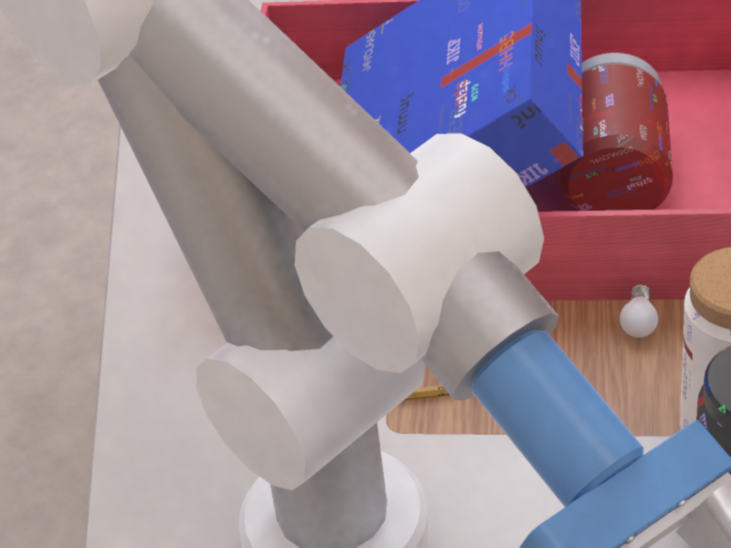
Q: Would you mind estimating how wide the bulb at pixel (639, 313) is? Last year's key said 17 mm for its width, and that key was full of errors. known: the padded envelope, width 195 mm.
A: 23 mm
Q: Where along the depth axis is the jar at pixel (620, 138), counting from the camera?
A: 1197 mm
